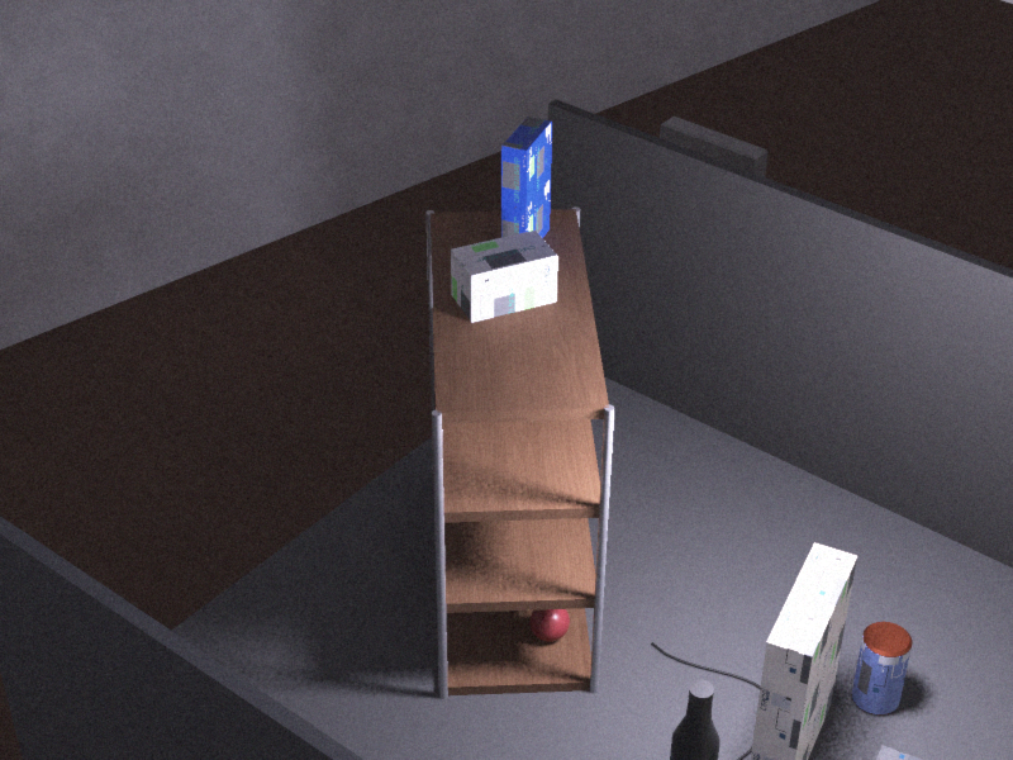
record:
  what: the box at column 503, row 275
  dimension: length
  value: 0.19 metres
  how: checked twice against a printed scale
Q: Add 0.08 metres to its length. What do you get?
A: 0.27 metres
